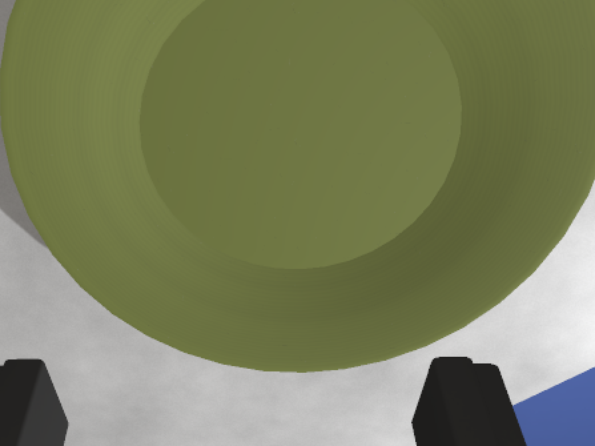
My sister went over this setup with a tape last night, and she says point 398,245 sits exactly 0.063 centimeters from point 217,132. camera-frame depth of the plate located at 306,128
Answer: Approx. 23.7 centimeters.
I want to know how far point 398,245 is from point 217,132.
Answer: Roughly 9.2 centimeters. The 0.063 centimeters figure must have the wrong number or unit.
